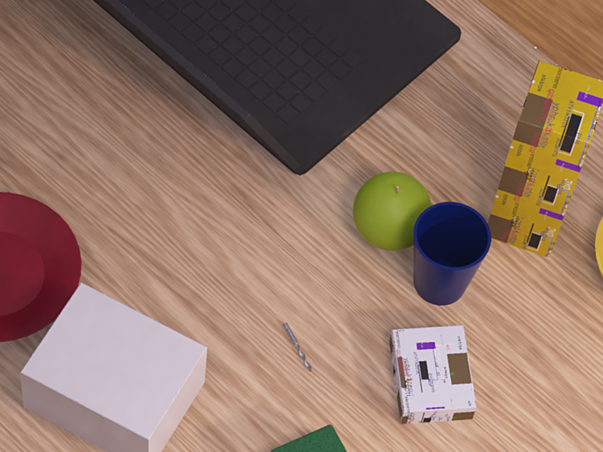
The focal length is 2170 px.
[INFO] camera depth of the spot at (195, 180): 2.12 m
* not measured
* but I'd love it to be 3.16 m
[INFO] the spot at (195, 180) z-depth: 2.12 m
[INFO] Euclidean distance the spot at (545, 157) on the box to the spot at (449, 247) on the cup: 0.16 m
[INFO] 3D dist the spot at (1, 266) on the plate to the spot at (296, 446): 0.34 m
